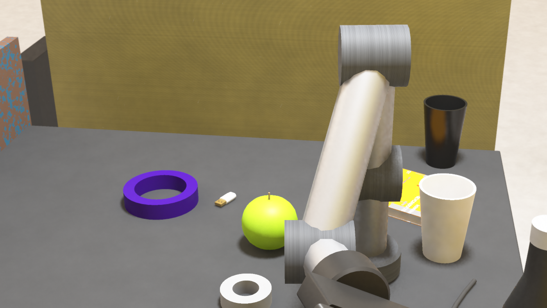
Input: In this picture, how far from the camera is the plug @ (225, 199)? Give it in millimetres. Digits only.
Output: 1199
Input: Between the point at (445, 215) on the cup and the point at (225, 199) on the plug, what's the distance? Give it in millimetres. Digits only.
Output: 335
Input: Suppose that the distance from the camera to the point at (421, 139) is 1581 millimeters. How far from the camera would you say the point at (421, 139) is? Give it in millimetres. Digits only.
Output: 1581
